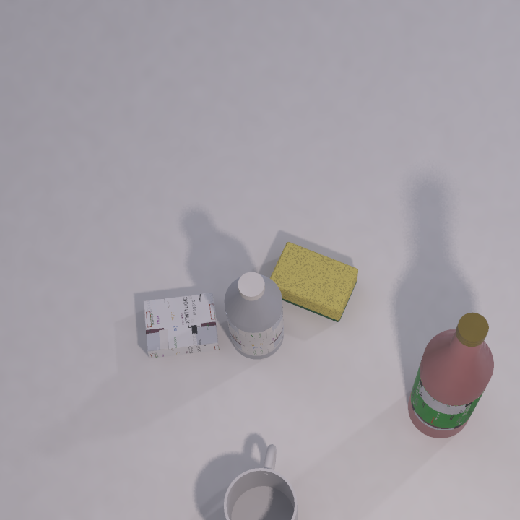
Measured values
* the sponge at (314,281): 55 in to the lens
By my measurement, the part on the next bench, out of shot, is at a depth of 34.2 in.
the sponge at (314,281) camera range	55 in
